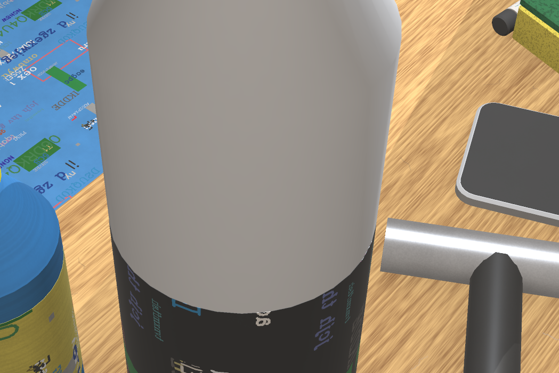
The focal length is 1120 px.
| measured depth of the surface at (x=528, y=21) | 26 inches |
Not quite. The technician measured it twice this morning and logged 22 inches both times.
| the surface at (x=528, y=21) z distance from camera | 22 inches |
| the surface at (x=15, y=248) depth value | 13.6 inches |
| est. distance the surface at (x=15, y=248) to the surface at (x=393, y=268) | 6.7 inches |
